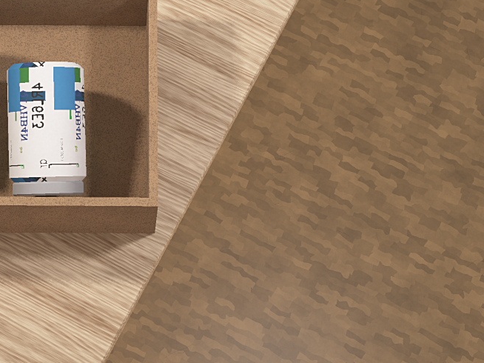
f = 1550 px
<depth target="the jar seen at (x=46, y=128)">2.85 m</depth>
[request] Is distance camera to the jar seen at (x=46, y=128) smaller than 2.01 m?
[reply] No.
